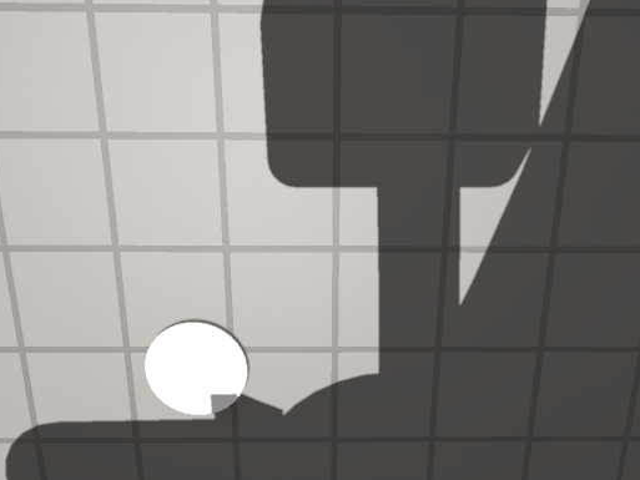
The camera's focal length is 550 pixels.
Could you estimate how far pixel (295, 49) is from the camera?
Looks like 114 mm.
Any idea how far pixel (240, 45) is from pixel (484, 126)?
My estimate is 53 mm.
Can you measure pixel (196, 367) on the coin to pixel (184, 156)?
Estimated: 48 mm.
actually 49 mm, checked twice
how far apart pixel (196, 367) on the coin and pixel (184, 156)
Straight line: 49 mm.
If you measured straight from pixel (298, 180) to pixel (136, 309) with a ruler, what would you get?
I get 49 mm.
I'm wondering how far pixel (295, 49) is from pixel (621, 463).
I get 129 mm.
